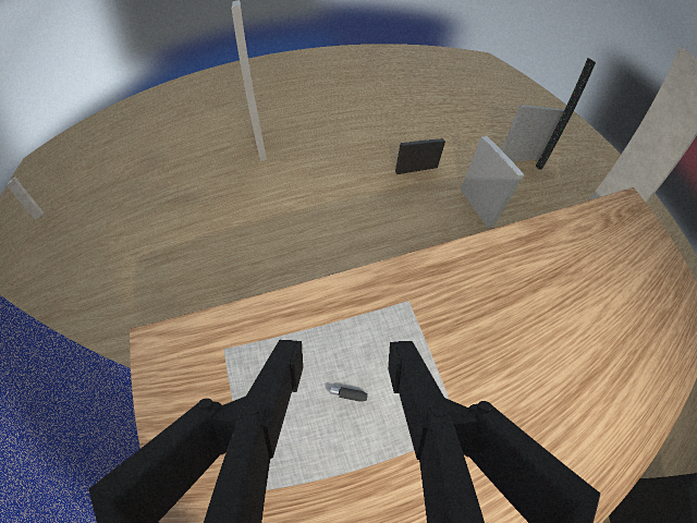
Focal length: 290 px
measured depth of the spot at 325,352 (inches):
16
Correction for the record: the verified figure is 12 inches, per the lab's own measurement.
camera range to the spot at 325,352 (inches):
12
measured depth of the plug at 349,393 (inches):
11
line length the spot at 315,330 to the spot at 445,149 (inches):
64
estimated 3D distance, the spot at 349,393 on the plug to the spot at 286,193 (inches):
48
